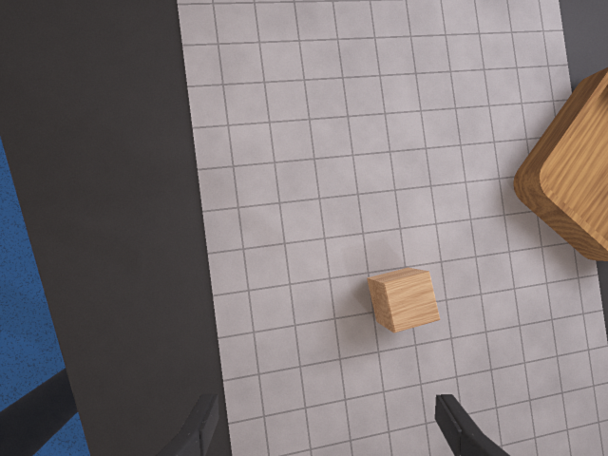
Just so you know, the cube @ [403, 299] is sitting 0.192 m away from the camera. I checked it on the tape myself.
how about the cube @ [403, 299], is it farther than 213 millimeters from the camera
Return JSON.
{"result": false}
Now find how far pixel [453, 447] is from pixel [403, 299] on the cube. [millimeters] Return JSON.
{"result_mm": 86}
